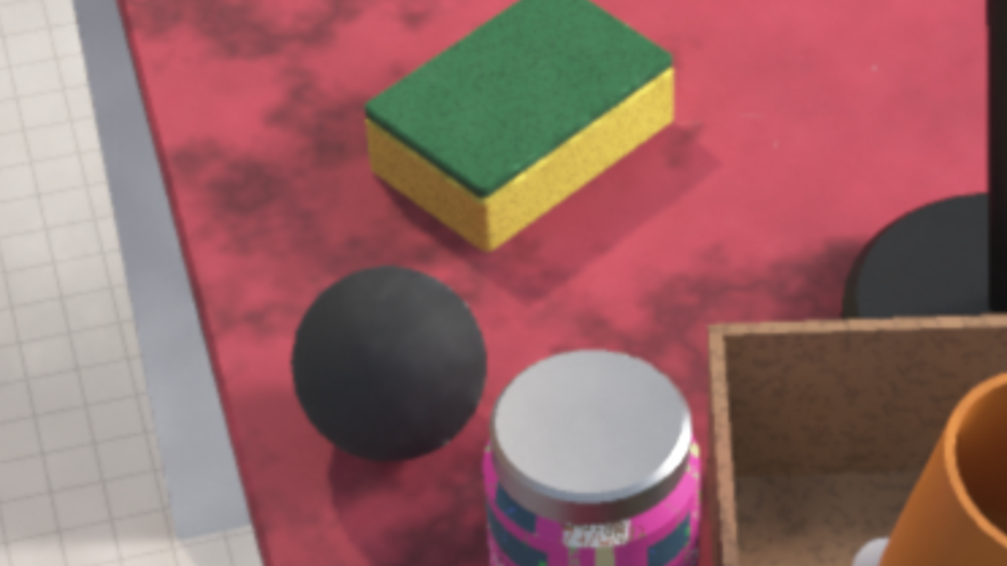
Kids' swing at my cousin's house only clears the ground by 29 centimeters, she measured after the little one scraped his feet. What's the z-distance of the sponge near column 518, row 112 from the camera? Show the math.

Physical size ≈ 7.1 cm
Edge pixels: (467, 37), (576, 189)
Size in the image = √((576 − 467)² + (189 − 37)²) = 187 px
Focal length ≈ 3250 px
Distance = focal length × physical size / size in the image = 3250 × 7.1 / 187 = 123.4 cm
